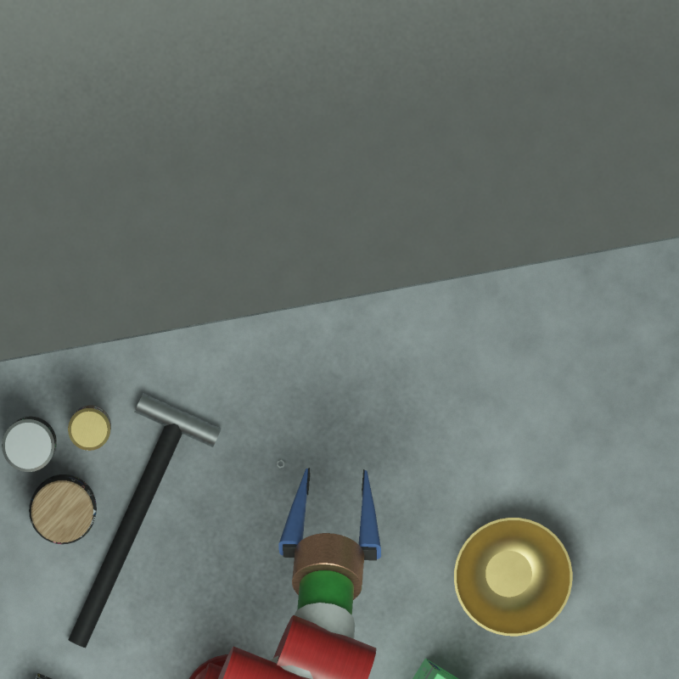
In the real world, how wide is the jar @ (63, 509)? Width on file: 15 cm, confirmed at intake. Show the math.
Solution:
Actual span = 15.0 cm, as given
There's nothing to calculate: the width is 15.0 cm.
